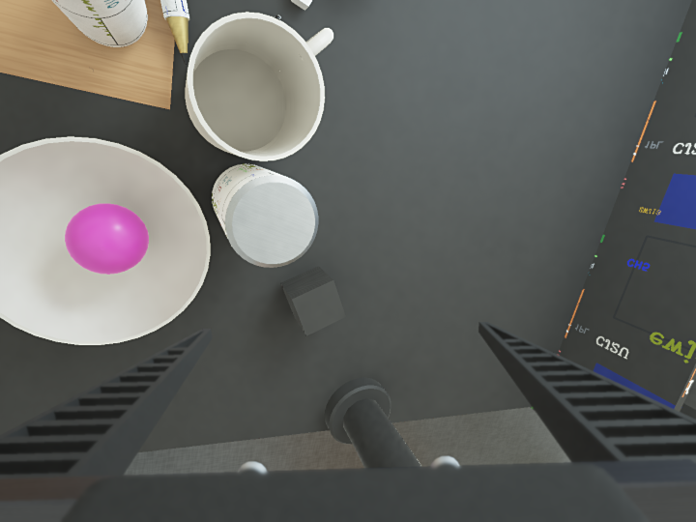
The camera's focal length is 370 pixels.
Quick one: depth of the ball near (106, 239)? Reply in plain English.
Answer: That's 27.4 cm.
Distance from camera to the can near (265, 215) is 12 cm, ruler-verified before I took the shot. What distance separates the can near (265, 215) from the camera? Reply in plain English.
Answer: Depth: 12 cm.
